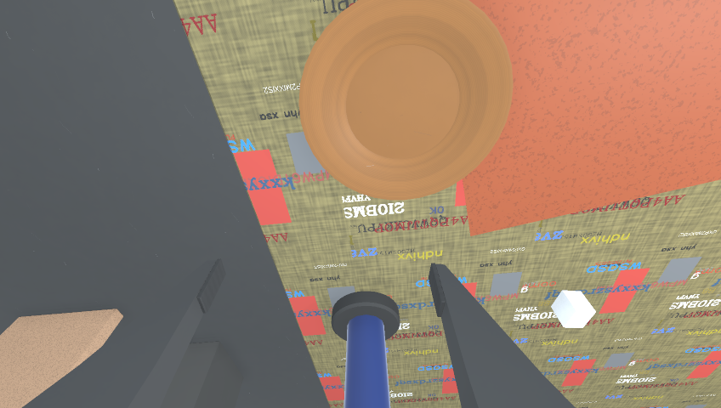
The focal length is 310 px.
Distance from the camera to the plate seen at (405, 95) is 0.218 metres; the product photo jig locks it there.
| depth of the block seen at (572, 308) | 0.326 metres |
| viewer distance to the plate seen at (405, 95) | 0.218 metres |
